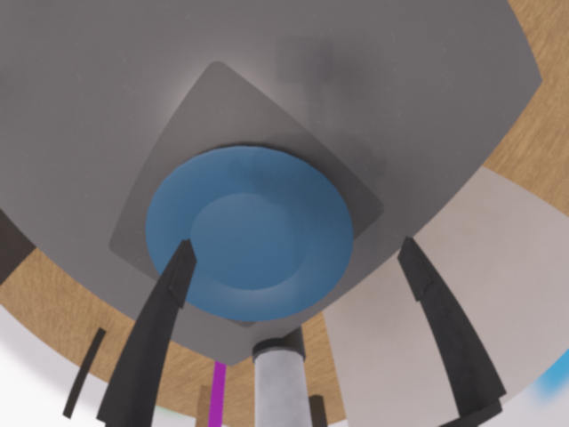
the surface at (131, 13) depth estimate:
0.137m.
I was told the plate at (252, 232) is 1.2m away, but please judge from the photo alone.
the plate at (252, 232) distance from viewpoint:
0.246m.
